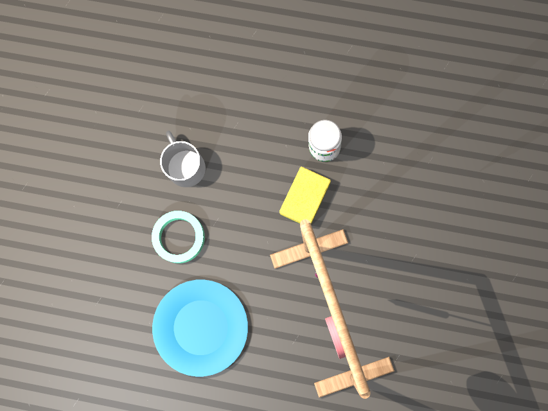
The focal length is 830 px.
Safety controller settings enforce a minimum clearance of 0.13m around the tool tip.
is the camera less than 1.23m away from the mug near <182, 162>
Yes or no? no
